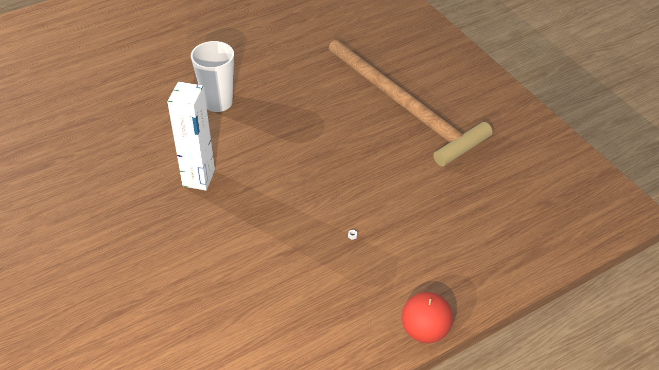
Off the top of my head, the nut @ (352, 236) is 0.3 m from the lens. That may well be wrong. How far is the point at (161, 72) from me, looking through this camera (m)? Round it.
about 1.5 m
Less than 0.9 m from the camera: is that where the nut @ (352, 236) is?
no
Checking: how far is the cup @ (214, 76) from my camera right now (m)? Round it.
about 1.4 m
